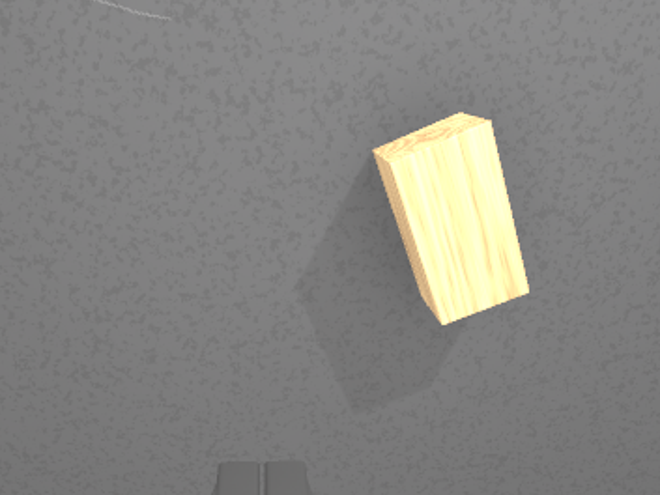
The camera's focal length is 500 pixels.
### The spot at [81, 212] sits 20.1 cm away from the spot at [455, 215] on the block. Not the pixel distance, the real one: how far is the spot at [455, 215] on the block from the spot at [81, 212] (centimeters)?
20.1

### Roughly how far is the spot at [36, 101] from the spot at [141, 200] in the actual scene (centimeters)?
7

